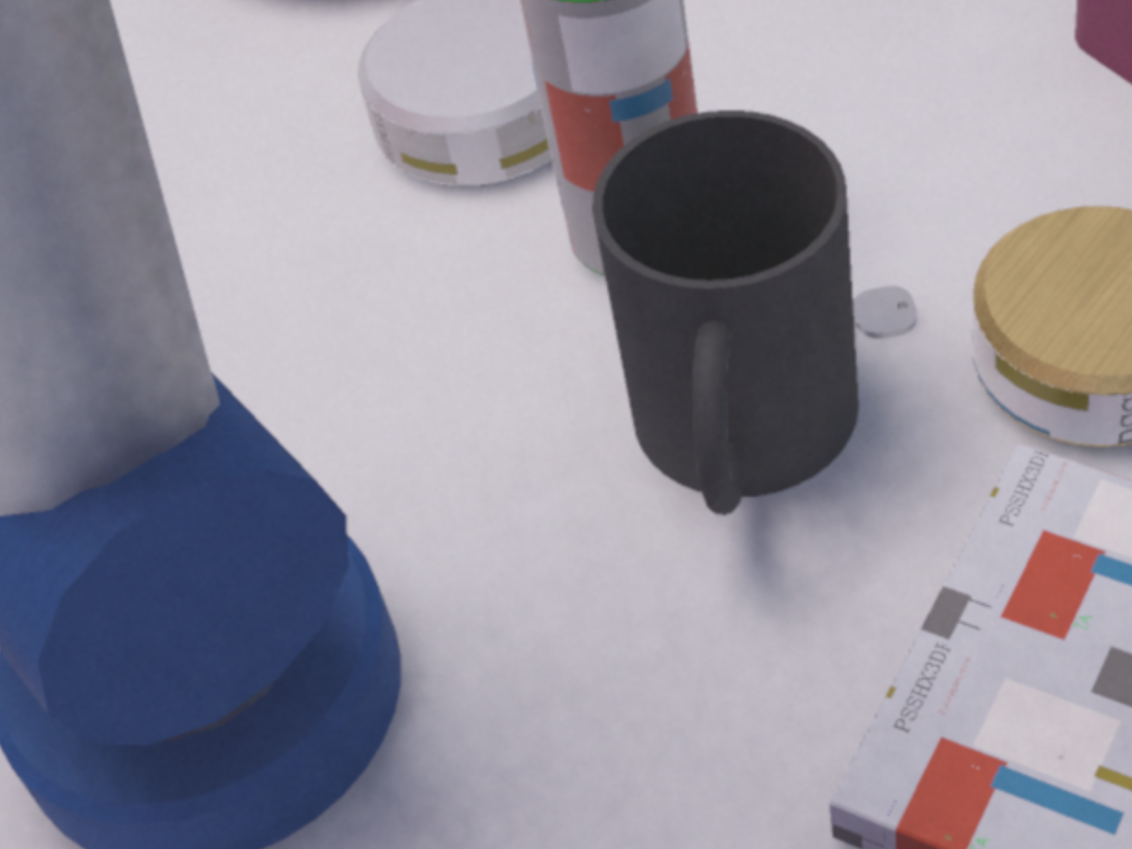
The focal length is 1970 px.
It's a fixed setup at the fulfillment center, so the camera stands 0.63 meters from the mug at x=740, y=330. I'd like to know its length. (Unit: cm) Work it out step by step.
Distance from the camera = 63.0 cm, as given
Opposite edges: (703, 111), (776, 492)
Apparent size = √((776 − 703)² + (492 − 111)²) = 388 px
Physical size = distance from the camera × apparent size / focal length = 63.0 × 388 / 1970 = 12.4 cm
